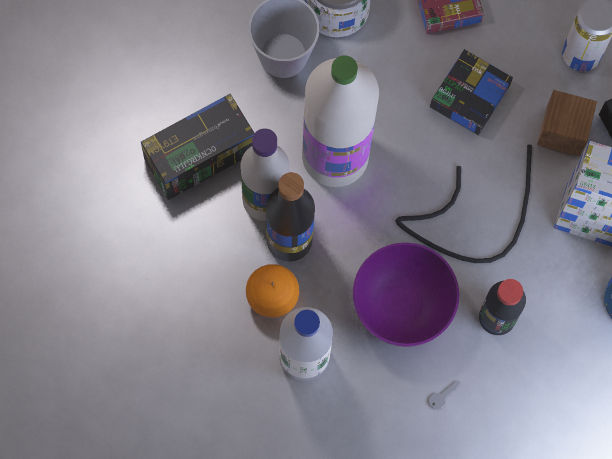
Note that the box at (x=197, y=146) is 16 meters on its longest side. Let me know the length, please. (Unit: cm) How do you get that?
16 meters can't be right, so I'll go by the picture.
Distance ≈ 229.6 cm
Opposite edges: (151, 172), (246, 120)
Size in the image = √((246 − 151)² + (172 − 120)²) = 108 px
Focal length ≈ 1800 px
Actual size = distance × size in the image ÷ focal length = 229.6 × 108 ÷ 1800 = 13.8 cm
